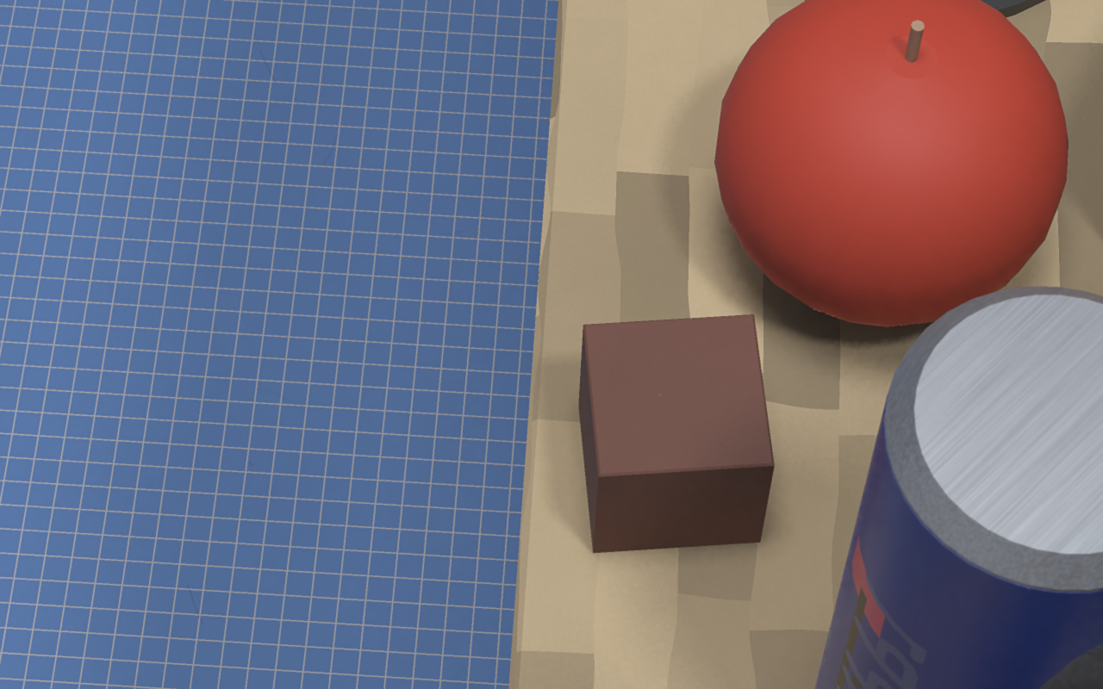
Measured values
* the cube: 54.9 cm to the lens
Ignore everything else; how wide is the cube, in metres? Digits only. 0.038
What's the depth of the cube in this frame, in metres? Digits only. 0.549
